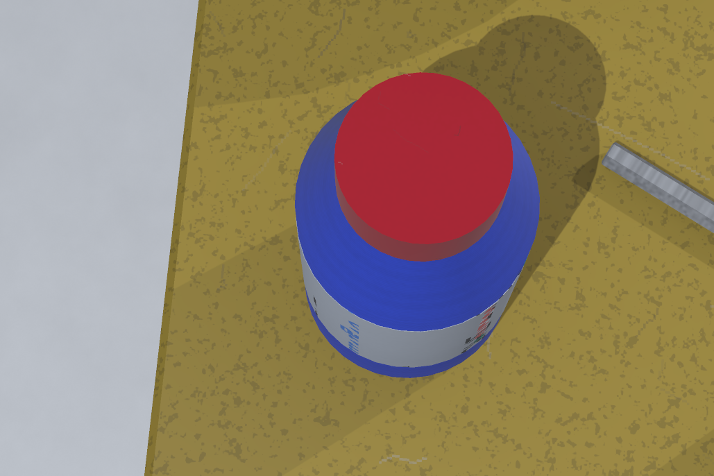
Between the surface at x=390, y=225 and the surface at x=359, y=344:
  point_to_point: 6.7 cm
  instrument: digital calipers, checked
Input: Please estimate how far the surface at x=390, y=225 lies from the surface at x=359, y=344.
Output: 6.7 cm
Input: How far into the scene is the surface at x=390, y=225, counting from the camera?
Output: about 28 cm
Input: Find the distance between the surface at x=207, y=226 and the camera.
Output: about 37.7 cm
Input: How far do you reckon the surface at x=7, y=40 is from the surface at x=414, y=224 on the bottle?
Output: about 101.3 cm
